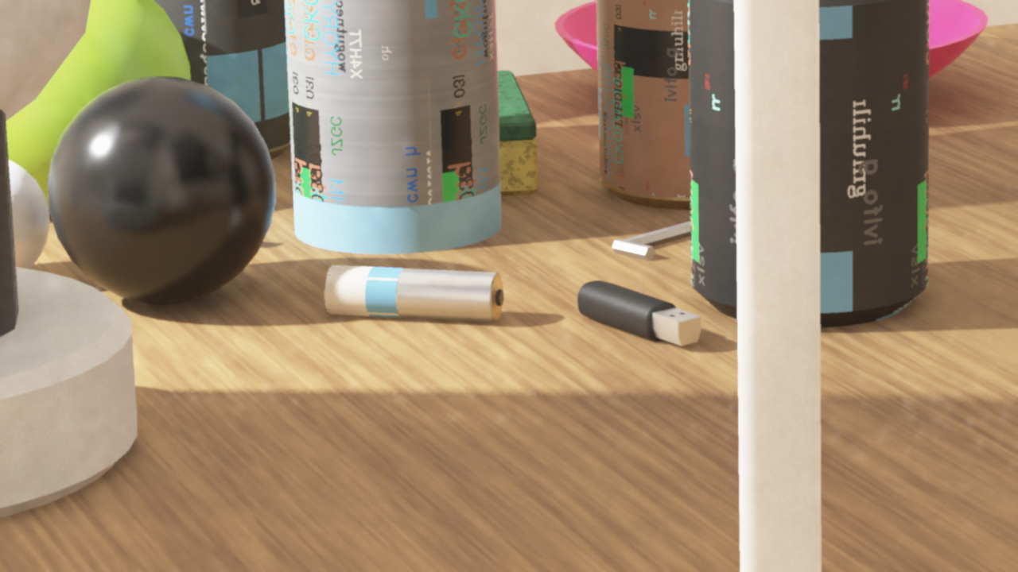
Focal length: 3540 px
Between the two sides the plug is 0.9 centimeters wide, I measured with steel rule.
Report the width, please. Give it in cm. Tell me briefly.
0.9 centimeters
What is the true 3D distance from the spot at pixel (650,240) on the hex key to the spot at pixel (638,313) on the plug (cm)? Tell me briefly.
8.1 centimeters
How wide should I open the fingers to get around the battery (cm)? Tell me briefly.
1.1 centimeters
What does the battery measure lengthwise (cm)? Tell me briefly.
4.1 centimeters end to end.
